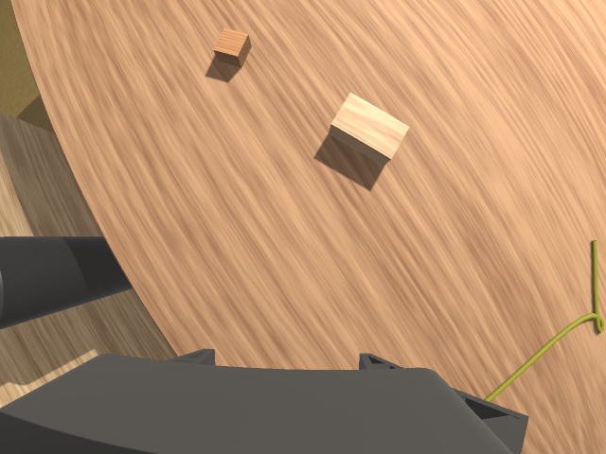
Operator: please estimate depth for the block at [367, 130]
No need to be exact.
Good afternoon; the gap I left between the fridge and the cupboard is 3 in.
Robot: 10 in
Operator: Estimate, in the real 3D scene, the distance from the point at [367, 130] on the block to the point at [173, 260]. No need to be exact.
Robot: 7 in
